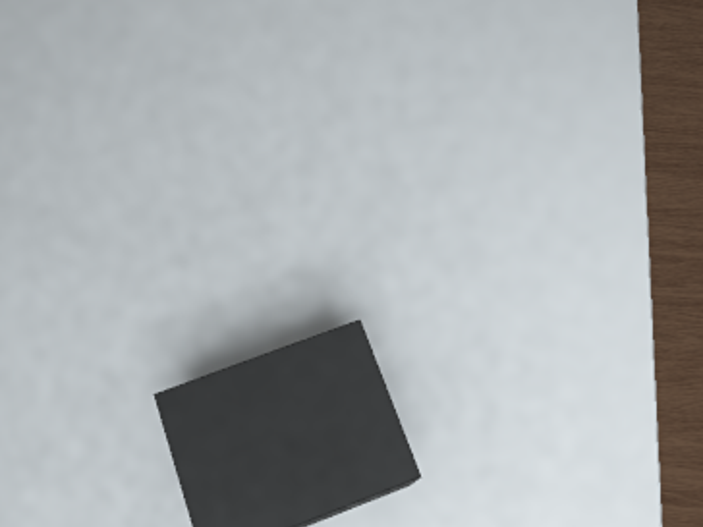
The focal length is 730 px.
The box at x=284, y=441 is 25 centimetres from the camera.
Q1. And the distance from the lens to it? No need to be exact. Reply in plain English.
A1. It's 25 centimetres away.

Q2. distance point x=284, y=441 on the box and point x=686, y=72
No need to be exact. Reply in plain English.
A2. Straight line: 110 centimetres.

